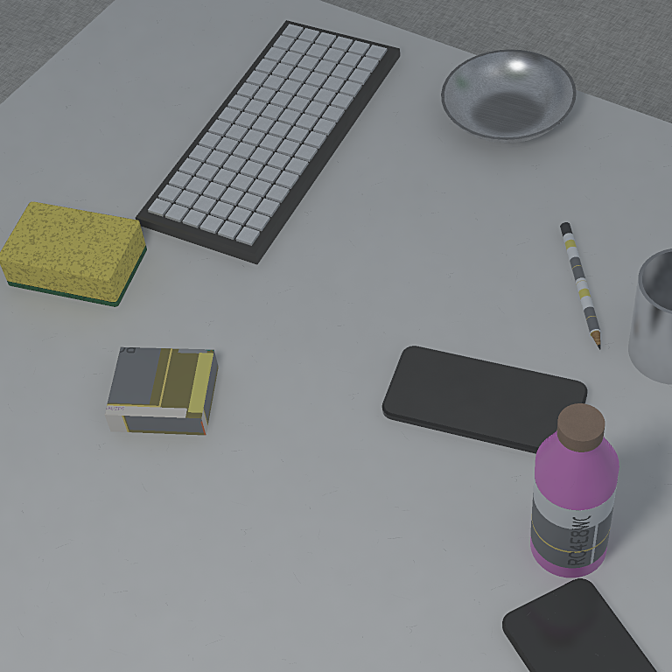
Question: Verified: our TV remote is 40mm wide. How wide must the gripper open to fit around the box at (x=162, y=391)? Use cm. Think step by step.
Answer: Depth: about 113.2 cm
Endpoints: (110, 388), (213, 392)
Apparent span = sqrt((213 - 110)^2 + (392 - 388)^2) = 103 px
Focal length: about 1370 px
Actual span = depth * apparent span / focal length = 113.2 * 103 / 1370 = 8.5 cm
